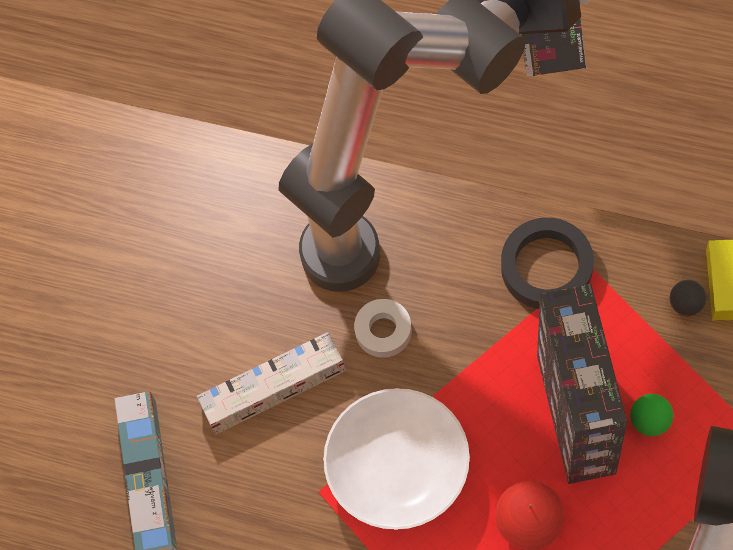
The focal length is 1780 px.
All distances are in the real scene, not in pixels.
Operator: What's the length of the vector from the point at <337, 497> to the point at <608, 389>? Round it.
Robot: About 1 foot.
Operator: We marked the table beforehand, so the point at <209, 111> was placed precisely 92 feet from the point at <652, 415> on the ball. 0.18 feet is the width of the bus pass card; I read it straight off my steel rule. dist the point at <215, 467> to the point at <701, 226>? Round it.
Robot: About 4 feet.
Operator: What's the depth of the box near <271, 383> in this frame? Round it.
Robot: About 7 feet.
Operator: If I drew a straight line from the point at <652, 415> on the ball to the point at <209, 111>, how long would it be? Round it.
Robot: That 92 feet doesn't fit this picture. I'd estimate 4 feet.
